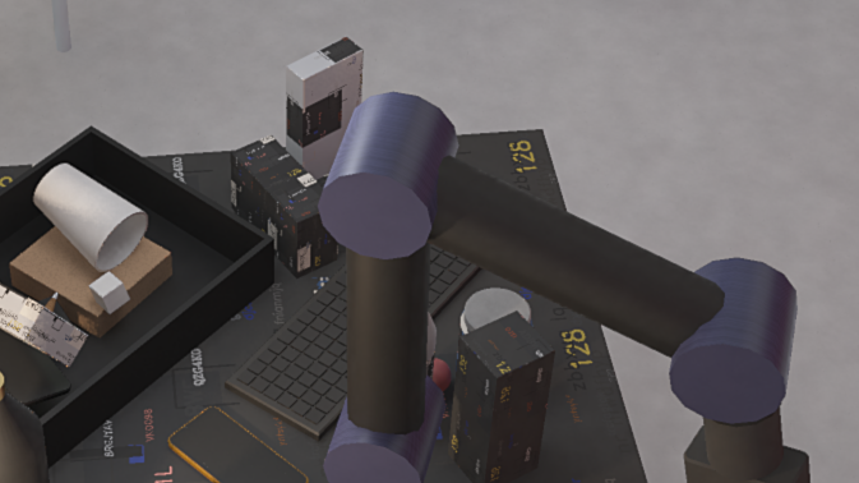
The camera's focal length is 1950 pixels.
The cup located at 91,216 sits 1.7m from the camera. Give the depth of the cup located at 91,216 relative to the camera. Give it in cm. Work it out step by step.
Depth ≈ 170.0 cm (your figure)
There's nothing to calculate: the depth is 170.0 cm.
